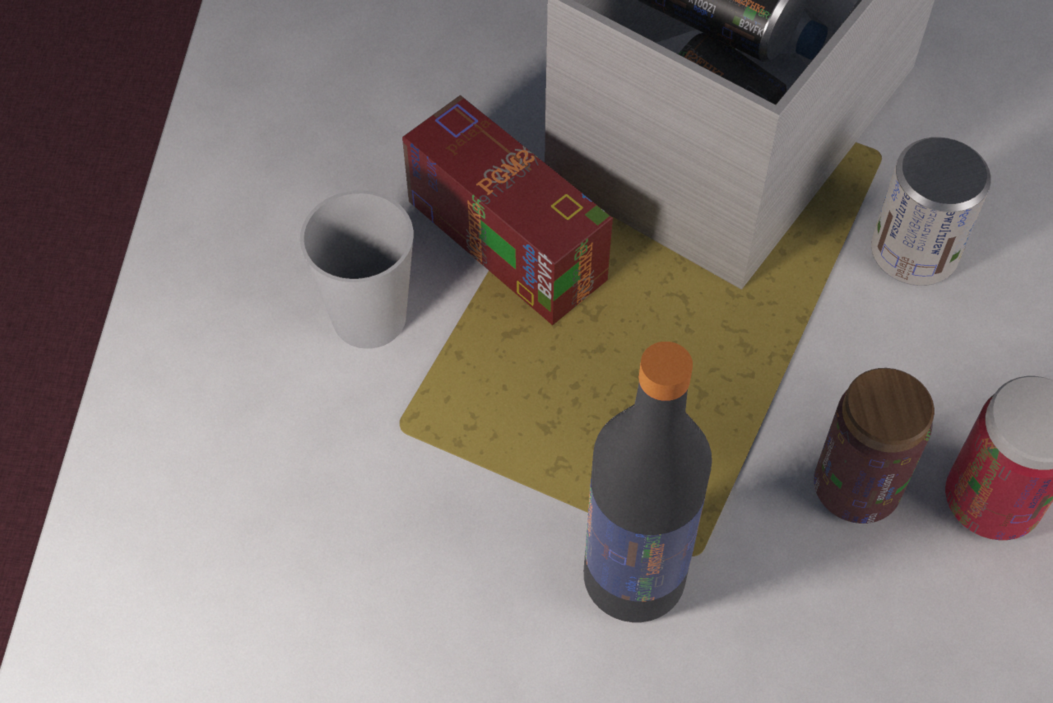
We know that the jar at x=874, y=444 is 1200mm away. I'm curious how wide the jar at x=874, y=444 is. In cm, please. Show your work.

Distance = 120.0 cm (as stated)
Opposite edges: (830, 425), (916, 465)
Size in pixels = √((916 − 830)² + (465 − 425)²) = 95 px
Focal length ≈ 1550 px
Actual size = distance × size in pixels / focal length = 120.0 × 95 / 1550 = 7.4 cm
